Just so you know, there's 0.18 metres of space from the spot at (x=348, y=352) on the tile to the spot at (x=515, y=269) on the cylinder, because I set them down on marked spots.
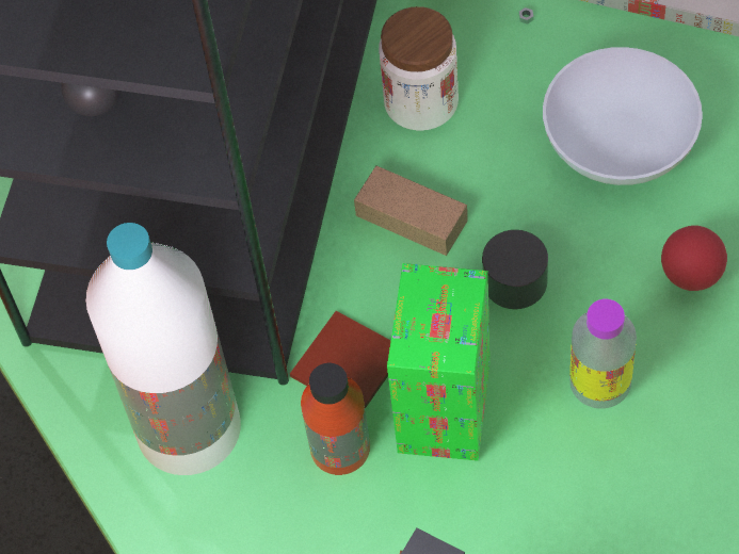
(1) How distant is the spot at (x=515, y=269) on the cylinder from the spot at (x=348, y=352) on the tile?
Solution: In the real scene, the spot at (x=348, y=352) on the tile and the spot at (x=515, y=269) on the cylinder are separated by 0.18 metres, point to point.
